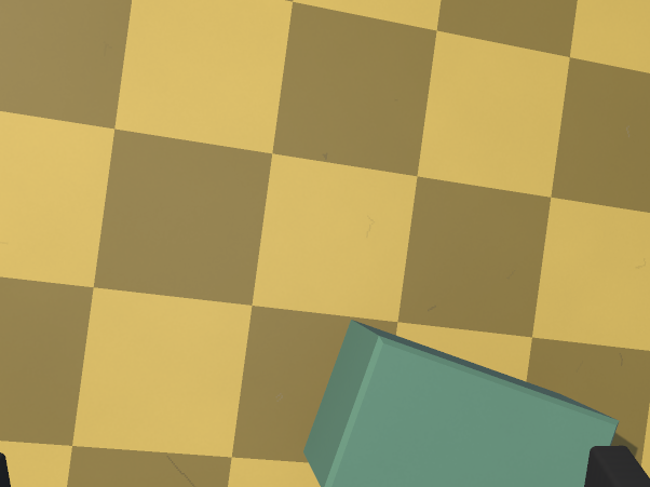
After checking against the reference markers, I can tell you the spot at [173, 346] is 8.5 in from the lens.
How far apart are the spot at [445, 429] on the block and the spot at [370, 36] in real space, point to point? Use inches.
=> 5
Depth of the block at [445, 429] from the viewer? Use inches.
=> 7.7
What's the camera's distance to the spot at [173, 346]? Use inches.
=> 8.5
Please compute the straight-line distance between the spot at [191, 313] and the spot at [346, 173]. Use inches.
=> 2.7
